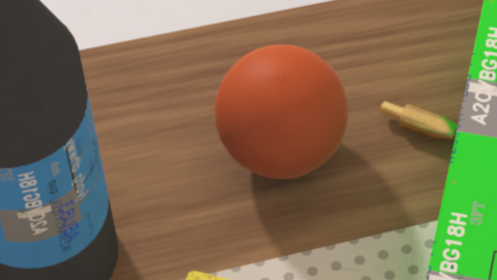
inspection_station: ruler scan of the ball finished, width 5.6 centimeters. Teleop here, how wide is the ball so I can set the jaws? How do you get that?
Real size: about 5.6 cm (from the question)
So the width is 5.6 cm.
